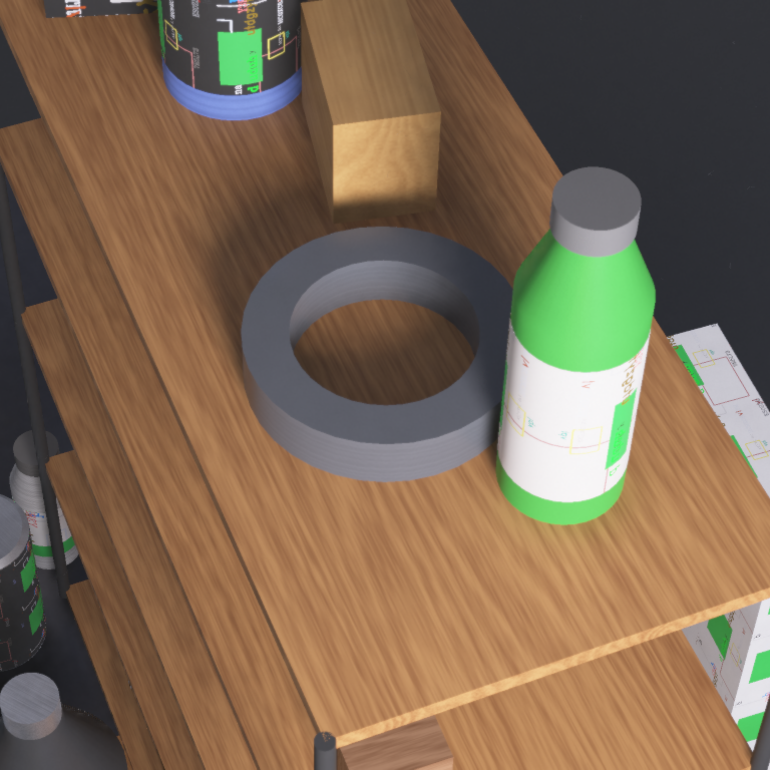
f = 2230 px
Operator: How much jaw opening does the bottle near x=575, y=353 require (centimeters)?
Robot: Roughly 4.9 centimeters
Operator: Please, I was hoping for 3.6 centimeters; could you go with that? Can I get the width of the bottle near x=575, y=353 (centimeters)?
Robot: Roughly 4.9 centimeters
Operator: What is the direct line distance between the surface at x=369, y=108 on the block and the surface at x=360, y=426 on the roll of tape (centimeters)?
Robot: Roughly 14.4 centimeters
